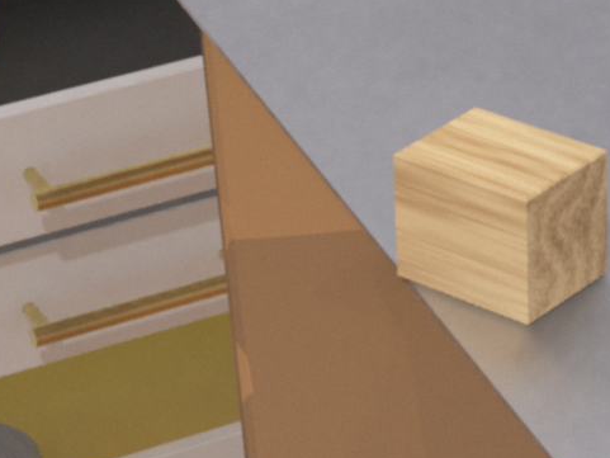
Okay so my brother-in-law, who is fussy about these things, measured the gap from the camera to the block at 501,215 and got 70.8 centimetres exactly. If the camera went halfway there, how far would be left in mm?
354
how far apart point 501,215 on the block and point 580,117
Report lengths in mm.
110
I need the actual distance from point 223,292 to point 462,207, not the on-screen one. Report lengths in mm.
926
